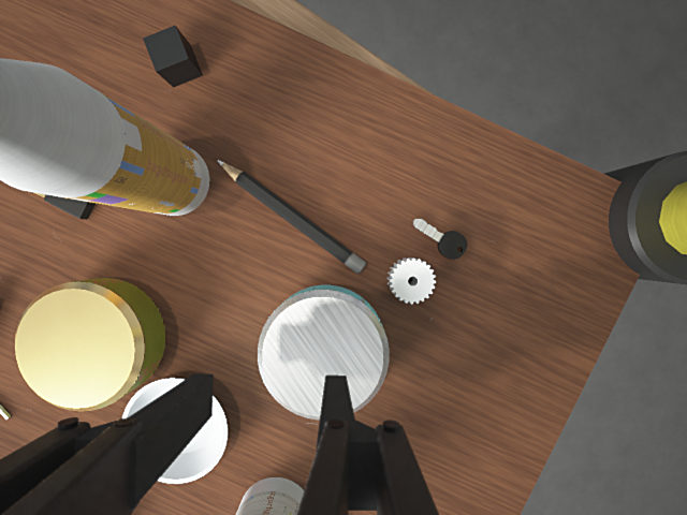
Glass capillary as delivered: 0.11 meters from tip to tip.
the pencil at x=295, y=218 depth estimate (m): 0.25
